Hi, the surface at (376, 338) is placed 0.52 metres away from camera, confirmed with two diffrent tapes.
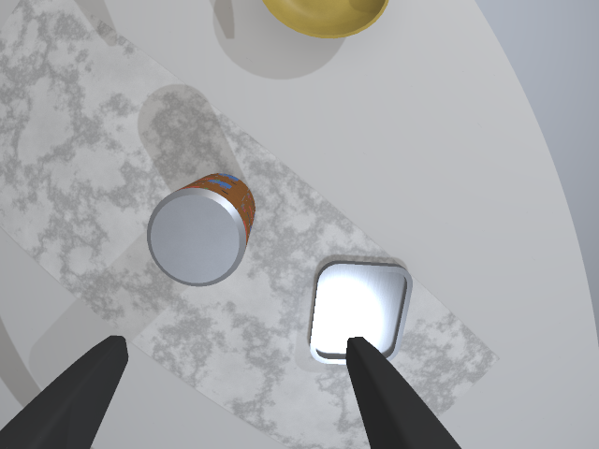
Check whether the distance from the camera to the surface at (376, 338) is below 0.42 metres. No
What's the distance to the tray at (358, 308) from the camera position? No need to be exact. 0.51 metres
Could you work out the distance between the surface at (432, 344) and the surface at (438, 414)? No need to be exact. 0.14 metres
